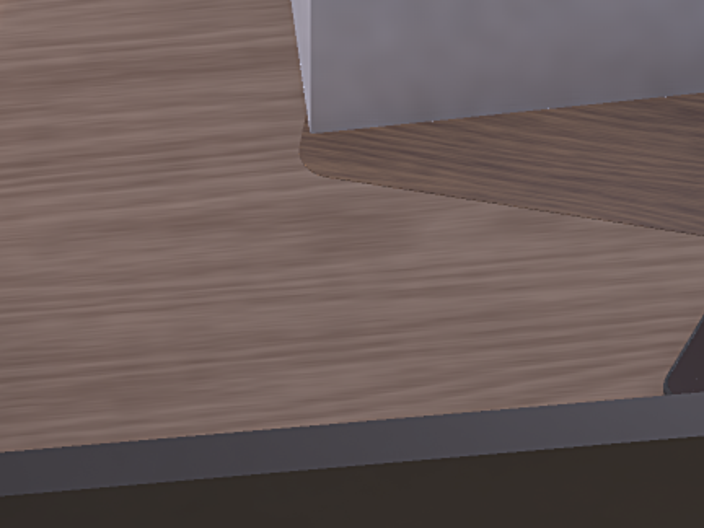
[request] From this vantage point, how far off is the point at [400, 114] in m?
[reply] 2.77
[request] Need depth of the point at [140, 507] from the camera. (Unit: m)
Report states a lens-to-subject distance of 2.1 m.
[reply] 2.1
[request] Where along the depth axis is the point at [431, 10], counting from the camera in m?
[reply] 2.6
